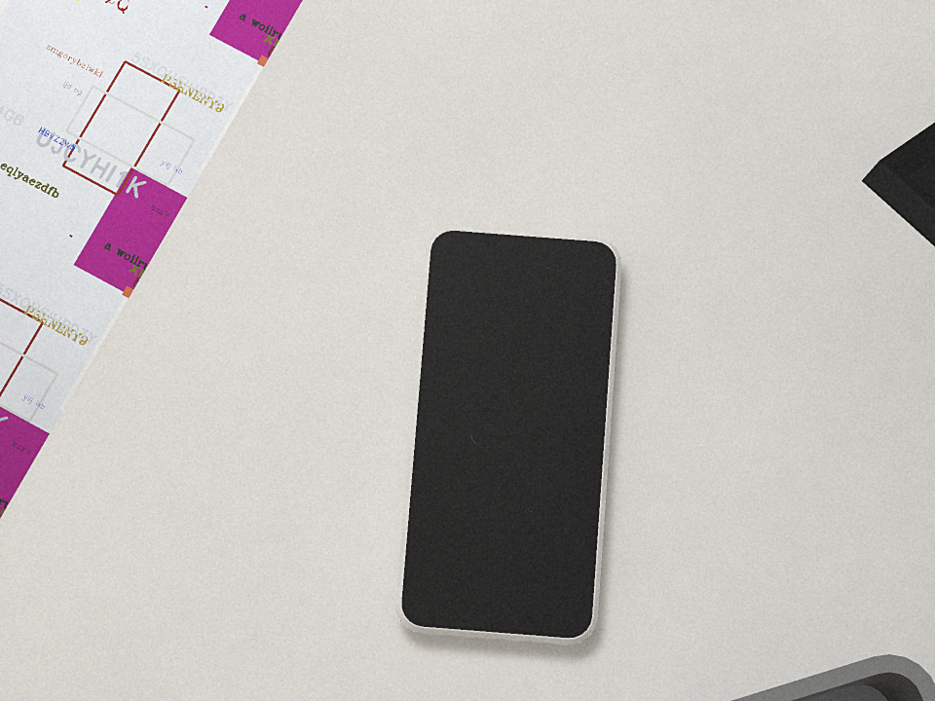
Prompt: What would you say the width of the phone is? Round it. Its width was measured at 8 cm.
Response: The physical width of the phone comes out to 8 cm.

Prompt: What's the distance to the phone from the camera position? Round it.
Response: The distance between the lens and the phone is 103 cm.

